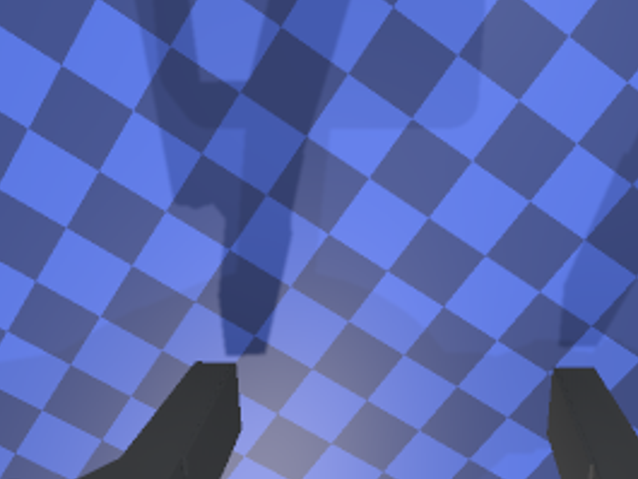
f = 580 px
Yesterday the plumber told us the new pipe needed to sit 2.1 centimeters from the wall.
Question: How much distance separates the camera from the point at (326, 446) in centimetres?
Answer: 14.5 centimeters

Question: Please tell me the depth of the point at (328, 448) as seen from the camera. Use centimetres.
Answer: 14.5 centimeters

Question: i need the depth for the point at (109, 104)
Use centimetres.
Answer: 11.8 centimeters

